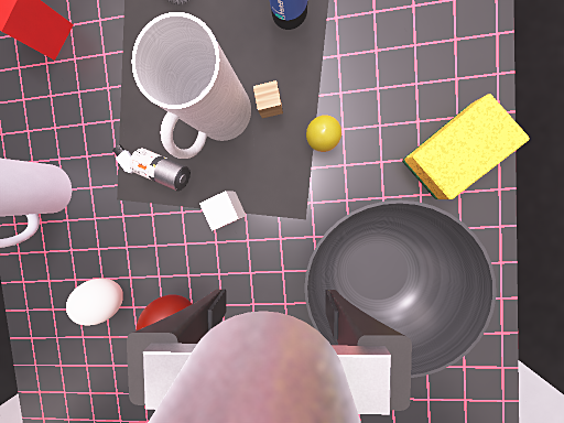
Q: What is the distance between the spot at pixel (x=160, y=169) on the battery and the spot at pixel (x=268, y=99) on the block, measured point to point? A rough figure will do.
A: 15 centimeters.
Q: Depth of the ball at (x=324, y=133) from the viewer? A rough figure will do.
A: 24 centimeters.
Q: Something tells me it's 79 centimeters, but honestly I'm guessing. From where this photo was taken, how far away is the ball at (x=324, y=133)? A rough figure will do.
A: 24 centimeters.
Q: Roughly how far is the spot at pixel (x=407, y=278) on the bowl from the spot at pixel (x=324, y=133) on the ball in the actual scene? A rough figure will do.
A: 20 centimeters.
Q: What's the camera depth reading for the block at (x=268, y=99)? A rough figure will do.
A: 25 centimeters.
